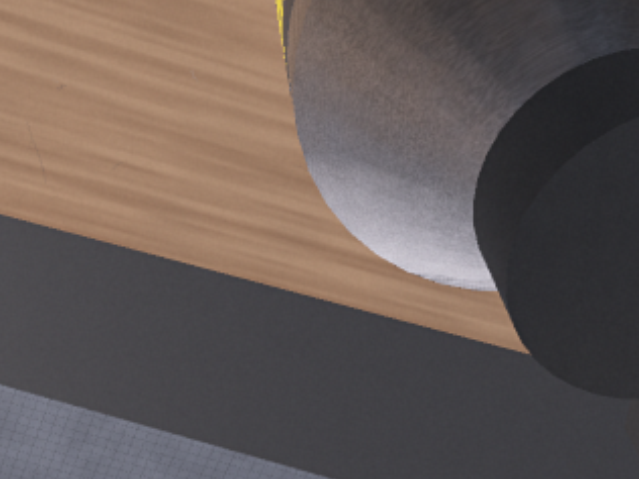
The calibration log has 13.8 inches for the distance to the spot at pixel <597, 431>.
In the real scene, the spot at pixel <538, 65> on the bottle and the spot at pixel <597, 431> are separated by 10.3 inches, point to point.
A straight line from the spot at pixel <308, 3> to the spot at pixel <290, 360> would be 7.7 inches long.
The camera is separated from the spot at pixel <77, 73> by 10.6 inches.
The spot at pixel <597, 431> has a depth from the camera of 13.8 inches.
